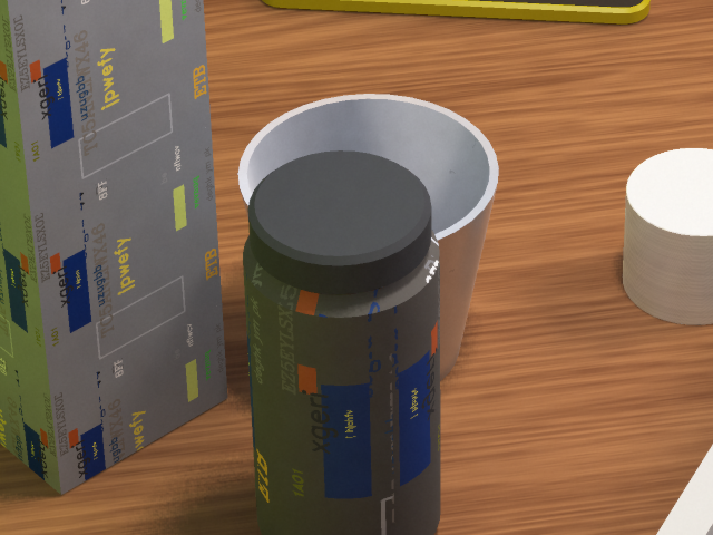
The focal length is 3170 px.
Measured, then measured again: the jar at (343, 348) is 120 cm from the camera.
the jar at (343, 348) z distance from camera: 120 cm
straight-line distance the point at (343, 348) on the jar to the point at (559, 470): 17 cm
